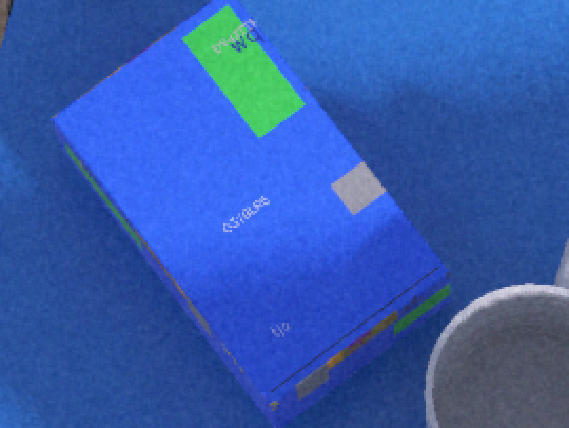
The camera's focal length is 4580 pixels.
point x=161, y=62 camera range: 1.9 meters
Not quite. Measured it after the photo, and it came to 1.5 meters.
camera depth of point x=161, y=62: 1.5 meters
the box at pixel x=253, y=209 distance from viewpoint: 1.5 meters
